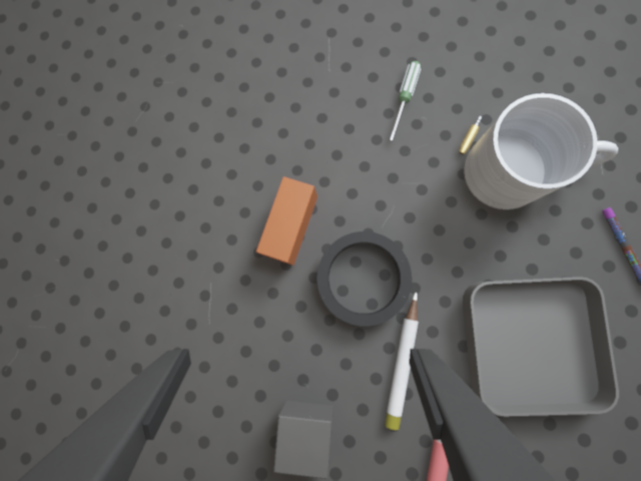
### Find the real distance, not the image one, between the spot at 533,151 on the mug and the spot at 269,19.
approx 35.3cm

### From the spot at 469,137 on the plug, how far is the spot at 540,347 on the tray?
approx 23.6cm

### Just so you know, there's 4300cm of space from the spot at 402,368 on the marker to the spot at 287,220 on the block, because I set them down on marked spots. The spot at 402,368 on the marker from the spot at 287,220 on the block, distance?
4300cm can't be right. It looks like about 19.2cm.

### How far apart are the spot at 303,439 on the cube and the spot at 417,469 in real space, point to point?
I get 13cm.

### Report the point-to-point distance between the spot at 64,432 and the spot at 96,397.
Around 5.1cm.

